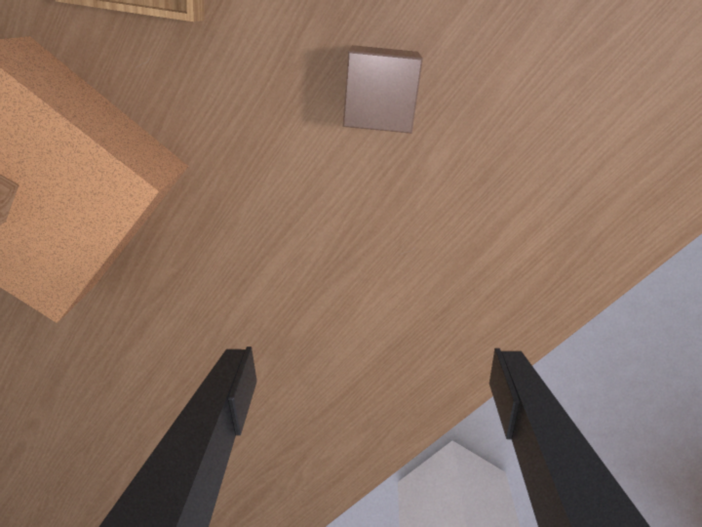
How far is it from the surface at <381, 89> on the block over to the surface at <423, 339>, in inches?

9.2

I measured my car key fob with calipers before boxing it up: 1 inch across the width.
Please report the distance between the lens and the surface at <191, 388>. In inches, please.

18.8

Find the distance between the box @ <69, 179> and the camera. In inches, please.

12.3

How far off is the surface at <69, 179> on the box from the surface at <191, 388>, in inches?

9.8

